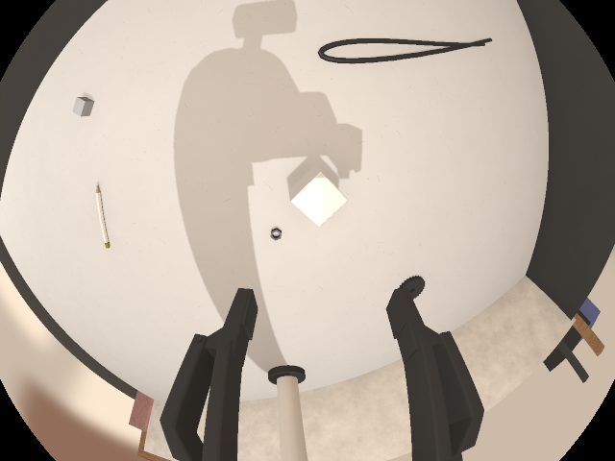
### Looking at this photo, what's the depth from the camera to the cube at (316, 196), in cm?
It's about 20.4 cm away.

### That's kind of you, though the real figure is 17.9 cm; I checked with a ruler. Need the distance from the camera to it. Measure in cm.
It's 17.9 cm away.

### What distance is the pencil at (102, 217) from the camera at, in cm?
18.3 cm.

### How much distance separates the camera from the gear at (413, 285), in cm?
The camera is 29.1 cm from the gear at (413, 285).

